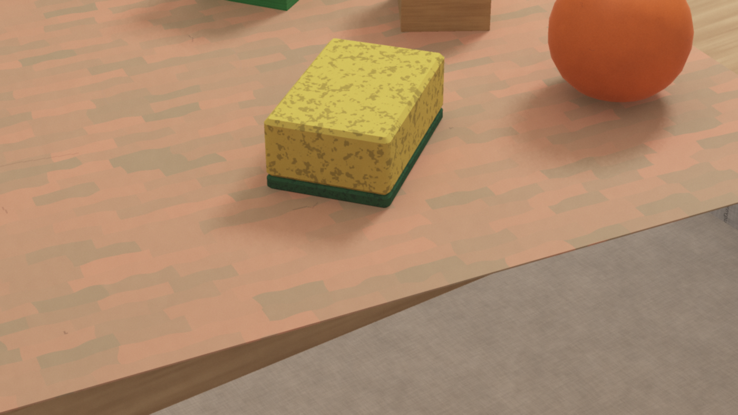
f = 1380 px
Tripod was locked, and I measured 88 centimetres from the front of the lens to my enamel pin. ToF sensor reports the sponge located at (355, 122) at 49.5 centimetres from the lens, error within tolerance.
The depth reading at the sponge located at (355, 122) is 49.5 centimetres.
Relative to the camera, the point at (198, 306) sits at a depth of 45.1 centimetres.
